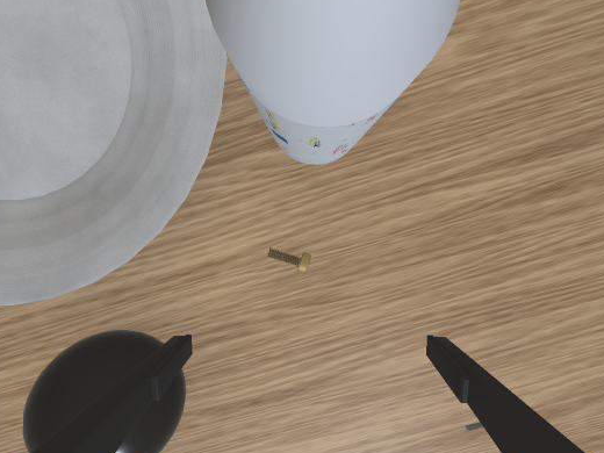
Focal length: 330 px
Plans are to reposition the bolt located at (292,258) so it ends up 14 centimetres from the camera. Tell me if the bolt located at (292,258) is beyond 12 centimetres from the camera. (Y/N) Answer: Y
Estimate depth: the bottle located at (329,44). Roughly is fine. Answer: 5 centimetres from the camera.
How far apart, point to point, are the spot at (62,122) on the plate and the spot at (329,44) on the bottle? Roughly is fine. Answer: Roughly 18 centimetres.
